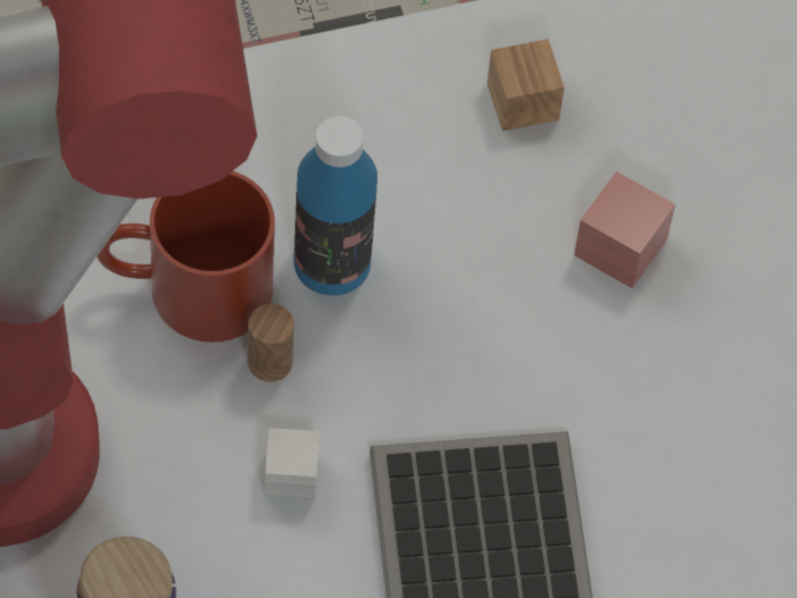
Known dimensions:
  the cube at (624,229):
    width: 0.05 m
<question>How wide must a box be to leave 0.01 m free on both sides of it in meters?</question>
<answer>0.07 m</answer>
